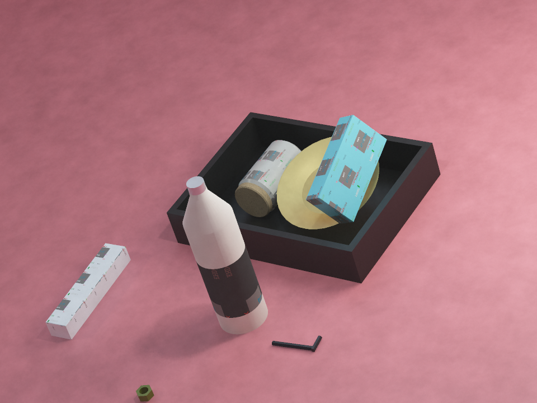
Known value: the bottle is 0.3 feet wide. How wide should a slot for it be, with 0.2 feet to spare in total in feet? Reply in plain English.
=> That would be 0.5 feet.
